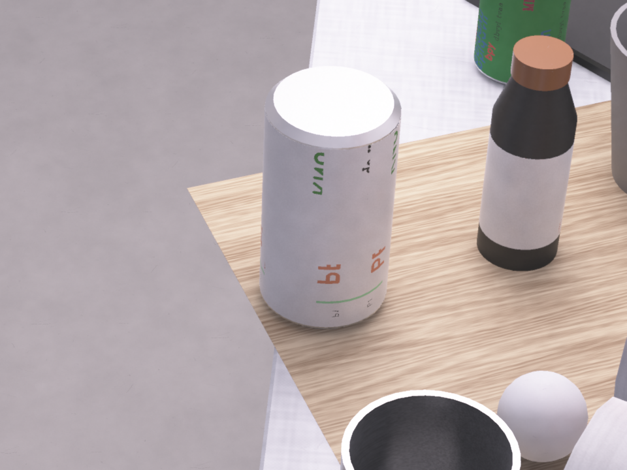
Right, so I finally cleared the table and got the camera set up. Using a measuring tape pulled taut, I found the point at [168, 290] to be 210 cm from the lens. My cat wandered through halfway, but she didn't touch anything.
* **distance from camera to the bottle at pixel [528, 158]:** 101.9 cm
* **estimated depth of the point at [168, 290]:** 210 cm
